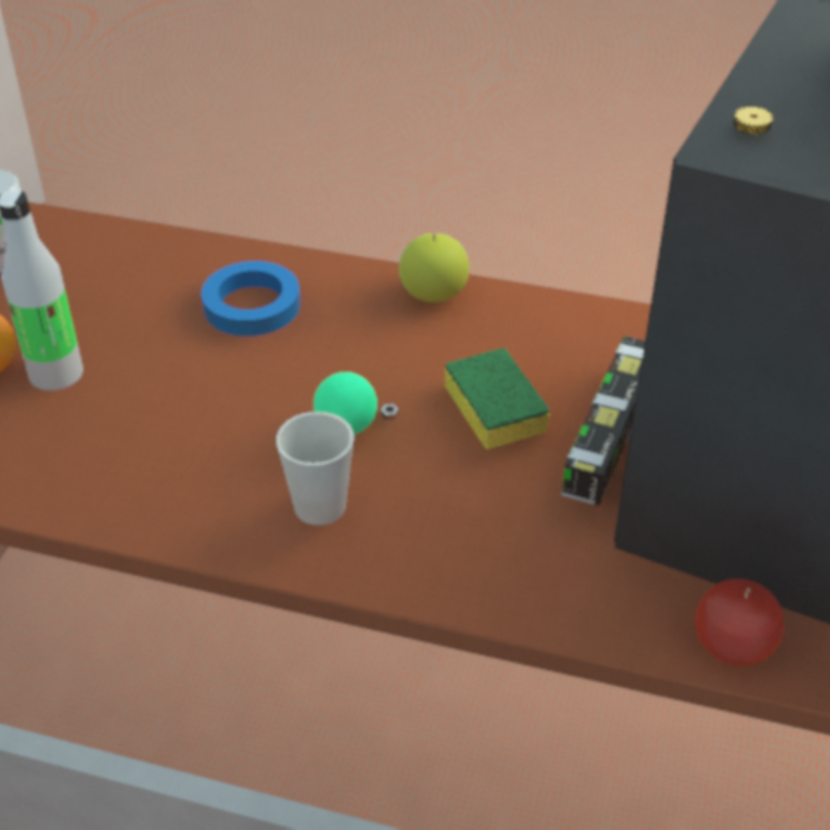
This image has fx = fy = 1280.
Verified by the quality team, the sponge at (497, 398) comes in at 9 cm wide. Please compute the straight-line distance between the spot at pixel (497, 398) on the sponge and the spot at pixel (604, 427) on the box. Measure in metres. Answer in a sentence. The vector from the spot at pixel (497, 398) on the sponge to the spot at pixel (604, 427) on the box has a length of 0.14 metres.
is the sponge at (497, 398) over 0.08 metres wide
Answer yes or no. yes
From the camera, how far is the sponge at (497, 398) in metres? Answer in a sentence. The z-distance from the camera to the sponge at (497, 398) is 1.52 metres.
